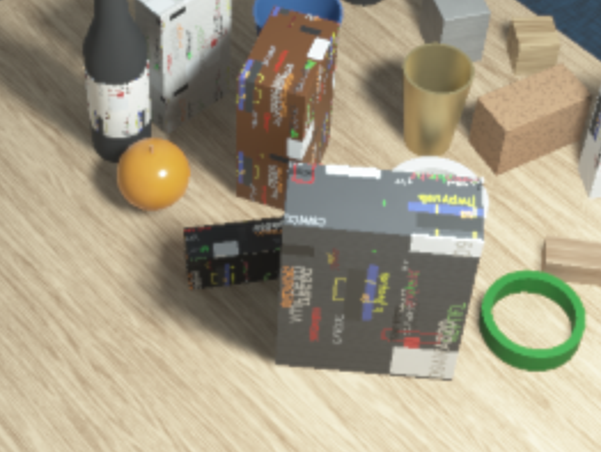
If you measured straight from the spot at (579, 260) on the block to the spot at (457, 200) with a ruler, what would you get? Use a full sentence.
Measured point to point, the spot at (579, 260) on the block and the spot at (457, 200) are 24.3 cm apart.
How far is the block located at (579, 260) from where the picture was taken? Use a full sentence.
Along the camera's viewing axis, the block located at (579, 260) is 133.6 cm out.
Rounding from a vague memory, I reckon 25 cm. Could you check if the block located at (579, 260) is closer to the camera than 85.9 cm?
no
